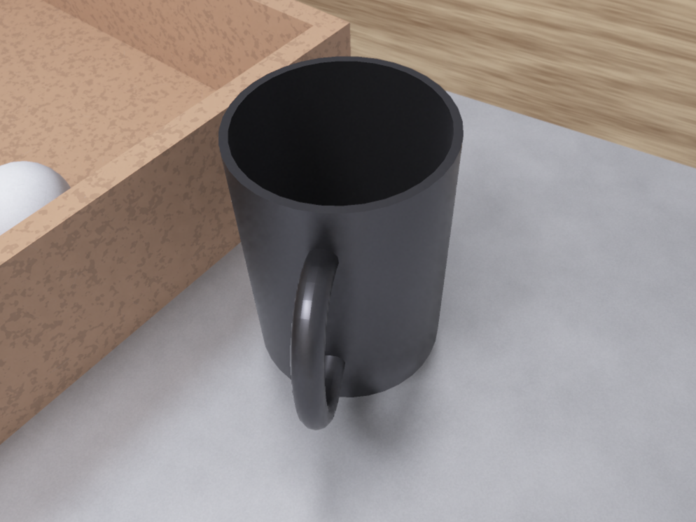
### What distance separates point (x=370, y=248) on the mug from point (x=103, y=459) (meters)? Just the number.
0.139

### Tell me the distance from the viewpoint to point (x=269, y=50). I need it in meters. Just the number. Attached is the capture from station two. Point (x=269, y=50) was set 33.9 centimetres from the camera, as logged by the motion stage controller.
0.339

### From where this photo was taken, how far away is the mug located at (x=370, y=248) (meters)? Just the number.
0.198

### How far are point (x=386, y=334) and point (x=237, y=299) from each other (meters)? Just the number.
0.091

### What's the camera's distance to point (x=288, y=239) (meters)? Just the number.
0.199

